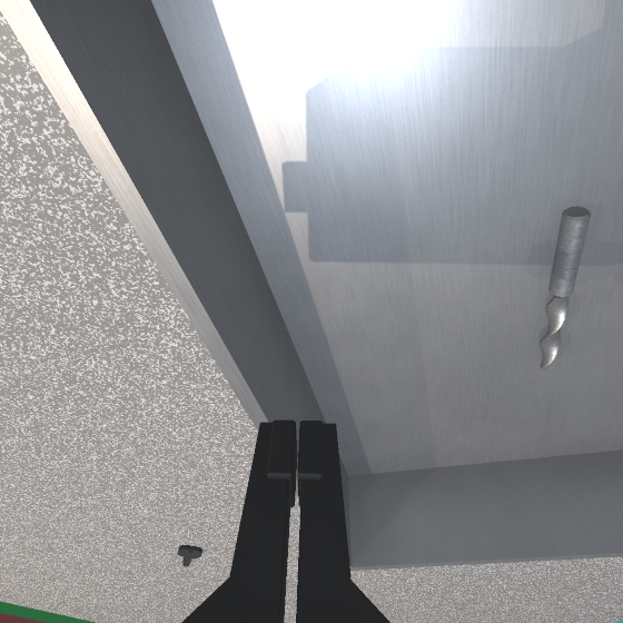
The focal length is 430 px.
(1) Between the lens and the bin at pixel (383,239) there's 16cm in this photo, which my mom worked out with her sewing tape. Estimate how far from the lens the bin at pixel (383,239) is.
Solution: 16cm
